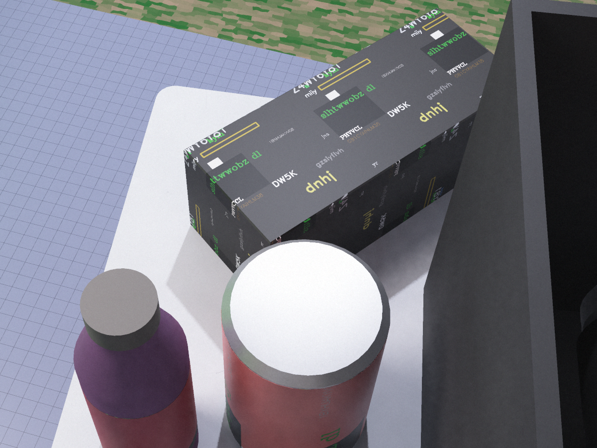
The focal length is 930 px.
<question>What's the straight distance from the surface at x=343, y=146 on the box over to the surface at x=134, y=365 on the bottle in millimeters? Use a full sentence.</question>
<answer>From the surface at x=343, y=146 on the box to the surface at x=134, y=365 on the bottle it is 187 millimetres.</answer>
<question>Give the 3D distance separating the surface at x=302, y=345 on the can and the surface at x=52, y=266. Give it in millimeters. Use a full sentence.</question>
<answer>The straight-line distance between the surface at x=302, y=345 on the can and the surface at x=52, y=266 is 206 millimetres.</answer>
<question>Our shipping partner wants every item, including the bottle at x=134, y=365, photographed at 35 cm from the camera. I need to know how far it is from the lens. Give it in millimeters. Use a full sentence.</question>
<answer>The depth of the bottle at x=134, y=365 is 372 millimetres.</answer>
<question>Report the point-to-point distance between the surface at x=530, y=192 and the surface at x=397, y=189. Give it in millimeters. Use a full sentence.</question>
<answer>In the real scene, the surface at x=530, y=192 and the surface at x=397, y=189 are separated by 220 millimetres, point to point.</answer>
